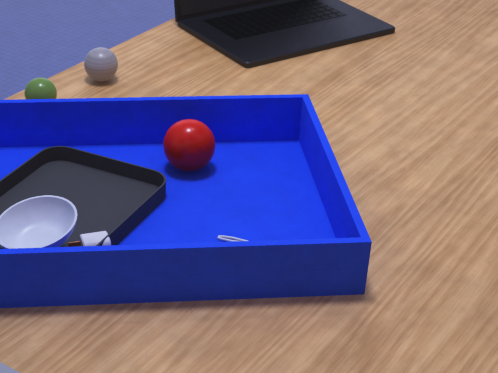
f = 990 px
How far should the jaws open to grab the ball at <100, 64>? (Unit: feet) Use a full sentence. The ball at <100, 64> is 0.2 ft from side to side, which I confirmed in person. The ball at <100, 64> has a width of 0.2 ft.
